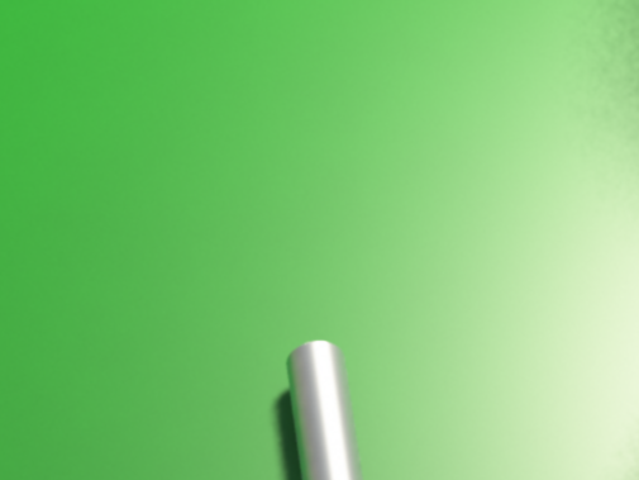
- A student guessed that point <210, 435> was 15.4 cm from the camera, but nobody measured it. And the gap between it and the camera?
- 79.3 cm
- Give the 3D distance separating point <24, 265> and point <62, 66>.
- 4.6 cm
